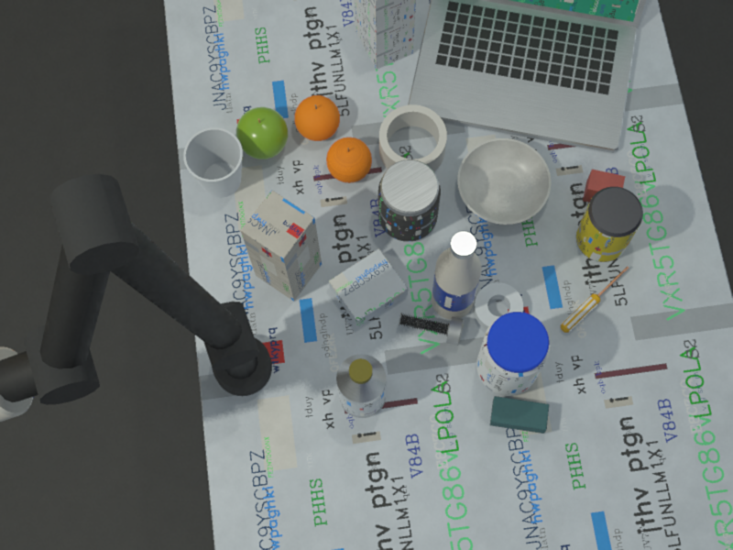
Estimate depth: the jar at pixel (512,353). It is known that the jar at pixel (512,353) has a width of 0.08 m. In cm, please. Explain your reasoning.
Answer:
Physical size = 8.0 cm (from the question)
Edges: (484, 339), (541, 368)
Size in pixels = sqrt((541 - 484)^2 + (368 - 339)^2) = 64 px
Focal length ≈ 1130 px
Depth = focal length * physical size / size in pixels = 1130 * 8.0 / 64 = 141.2 cm
